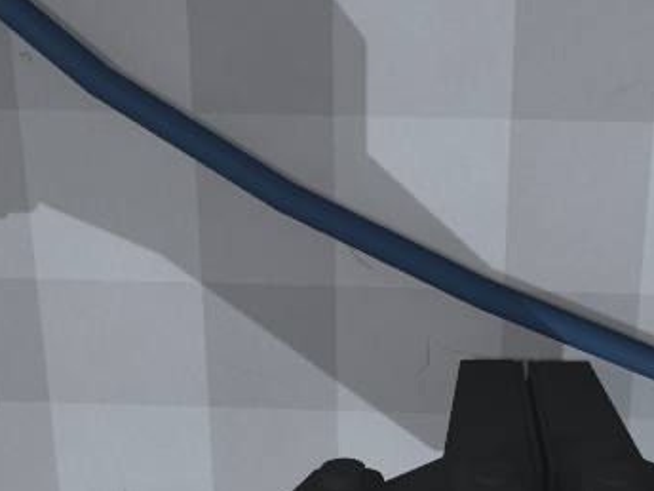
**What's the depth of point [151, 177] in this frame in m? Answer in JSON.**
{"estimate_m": 0.14}

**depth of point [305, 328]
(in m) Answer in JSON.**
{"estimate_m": 0.15}

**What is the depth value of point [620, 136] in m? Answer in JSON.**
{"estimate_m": 0.13}

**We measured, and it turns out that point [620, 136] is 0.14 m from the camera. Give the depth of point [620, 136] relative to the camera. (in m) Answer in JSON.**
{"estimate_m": 0.14}

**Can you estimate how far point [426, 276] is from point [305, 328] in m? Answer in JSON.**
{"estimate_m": 0.02}

